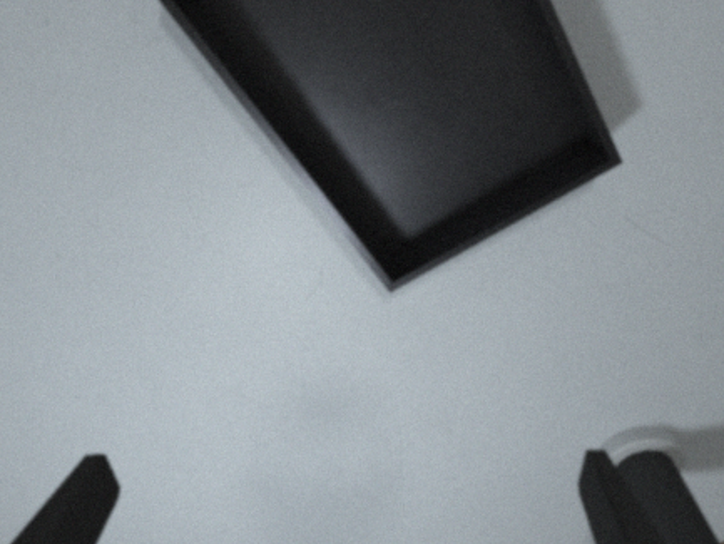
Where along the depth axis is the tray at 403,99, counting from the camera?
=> about 386 millimeters
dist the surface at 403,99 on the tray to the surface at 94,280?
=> about 305 millimeters
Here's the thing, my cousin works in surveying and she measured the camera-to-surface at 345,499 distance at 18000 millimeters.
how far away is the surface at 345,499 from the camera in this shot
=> It looks closer to 623 millimeters, so I'd double-check that 18000 millimeters.
